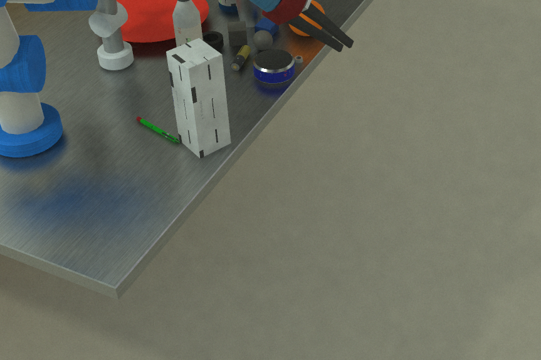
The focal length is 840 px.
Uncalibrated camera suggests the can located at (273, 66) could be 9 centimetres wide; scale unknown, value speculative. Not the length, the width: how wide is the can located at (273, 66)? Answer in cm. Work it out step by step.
Depth: about 168.6 cm
Endpoints: (253, 66), (294, 66)
Apparent size = 294 - 253 = 41 px
Actual size = depth * apparent size / focal length = 168.6 * 41 / 840 = 8.2 cm
